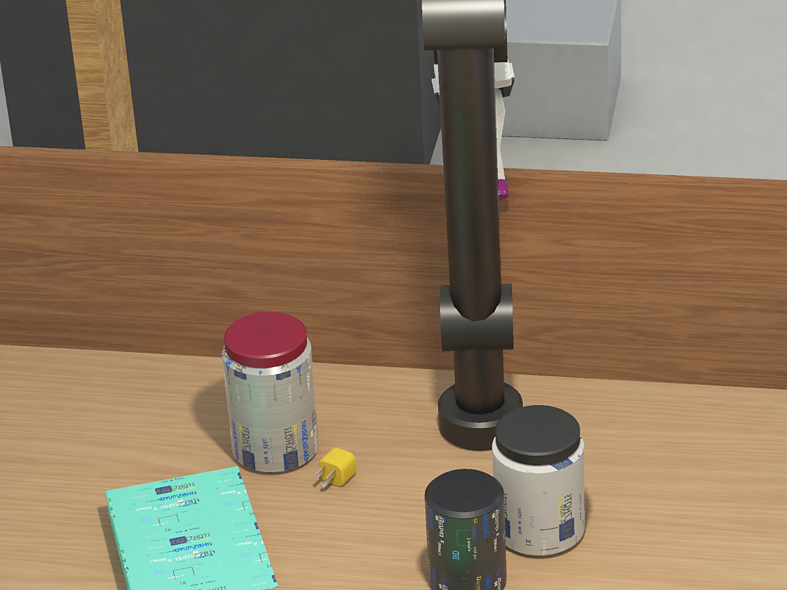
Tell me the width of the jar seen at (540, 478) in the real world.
Roughly 0.08 m.
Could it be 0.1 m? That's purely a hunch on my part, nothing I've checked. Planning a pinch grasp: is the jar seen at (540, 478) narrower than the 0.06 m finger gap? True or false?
False.
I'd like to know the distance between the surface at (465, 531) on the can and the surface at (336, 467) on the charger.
Roughly 0.24 m.
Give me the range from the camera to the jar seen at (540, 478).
Roughly 2.37 m.
